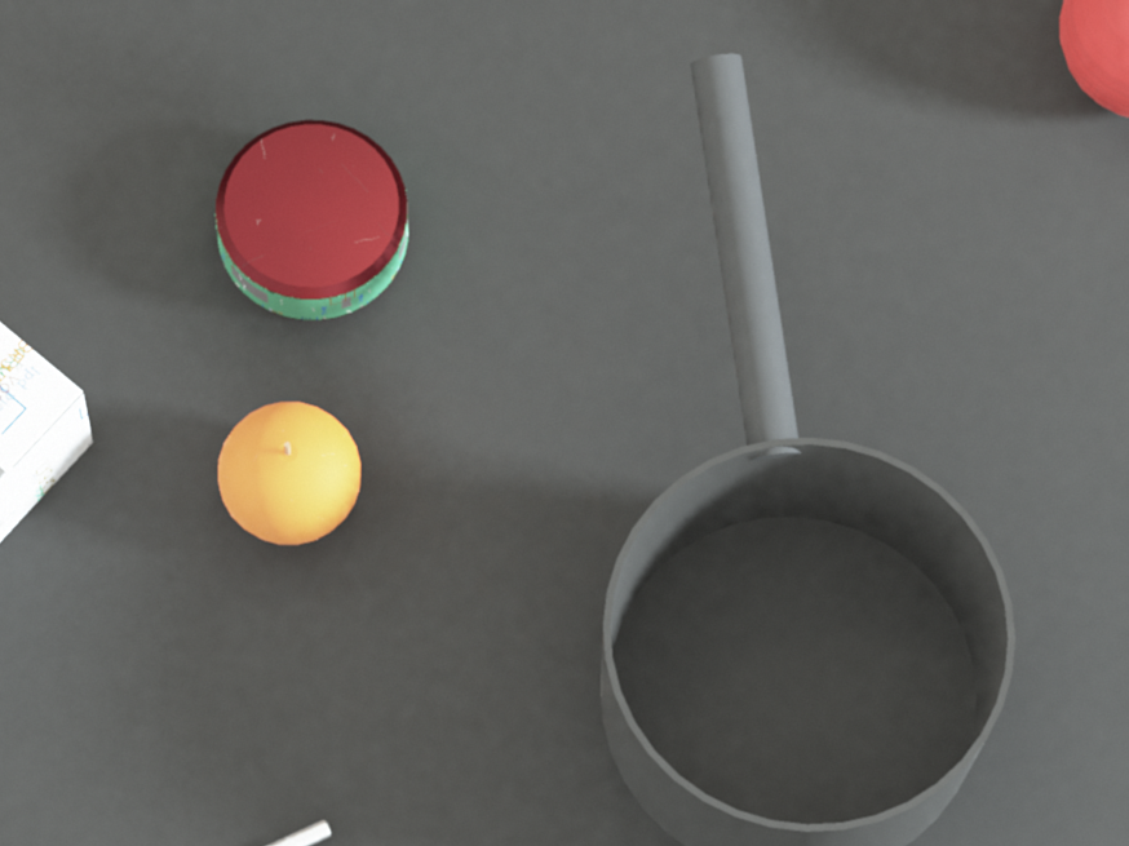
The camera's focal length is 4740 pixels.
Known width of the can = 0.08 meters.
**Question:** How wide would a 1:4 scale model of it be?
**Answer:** 0.02 meters

